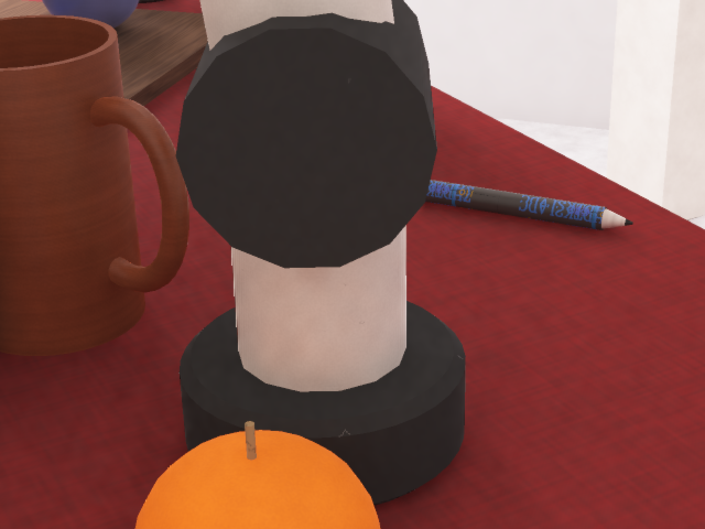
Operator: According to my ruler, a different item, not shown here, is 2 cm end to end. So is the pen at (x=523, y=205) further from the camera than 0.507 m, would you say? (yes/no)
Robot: Yes
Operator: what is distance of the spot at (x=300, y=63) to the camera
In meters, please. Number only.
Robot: 0.364
